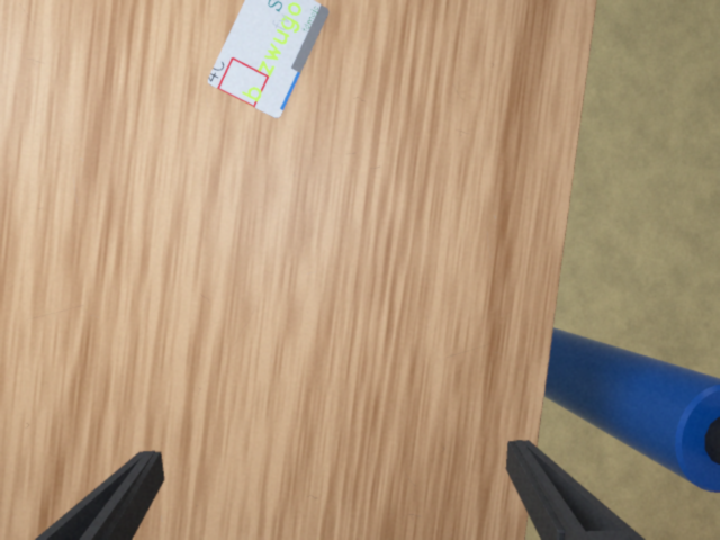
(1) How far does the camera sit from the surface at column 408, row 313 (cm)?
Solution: 35.7 cm
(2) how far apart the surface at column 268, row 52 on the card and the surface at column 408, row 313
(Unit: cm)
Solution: 21.1 cm
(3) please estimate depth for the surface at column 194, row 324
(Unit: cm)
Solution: 33.4 cm
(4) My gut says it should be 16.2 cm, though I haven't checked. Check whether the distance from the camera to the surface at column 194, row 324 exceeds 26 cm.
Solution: Yes
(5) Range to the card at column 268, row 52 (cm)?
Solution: 33.2 cm
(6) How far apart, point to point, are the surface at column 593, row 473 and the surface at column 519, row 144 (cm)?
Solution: 113.7 cm
